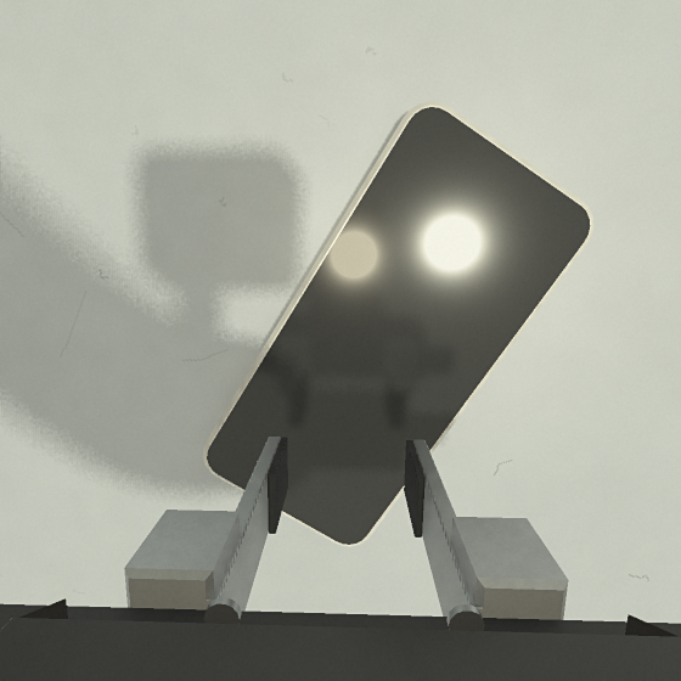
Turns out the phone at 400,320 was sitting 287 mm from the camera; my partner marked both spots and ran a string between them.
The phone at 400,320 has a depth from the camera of 287 mm.
